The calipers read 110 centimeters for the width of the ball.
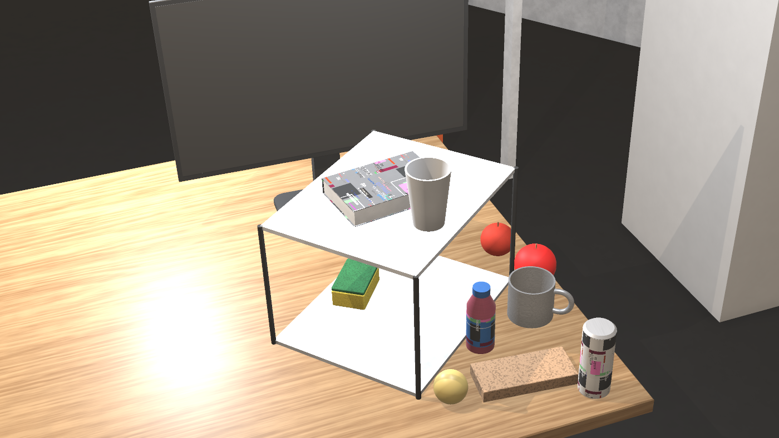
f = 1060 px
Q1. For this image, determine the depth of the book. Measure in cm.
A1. 175 centimeters.

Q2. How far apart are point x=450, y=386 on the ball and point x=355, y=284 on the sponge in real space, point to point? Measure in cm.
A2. 32 centimeters.

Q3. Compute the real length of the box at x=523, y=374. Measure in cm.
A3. 17 centimeters.

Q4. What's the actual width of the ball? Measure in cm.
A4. That 110 centimeters doesn't fit this picture. I'd estimate 5 centimeters.

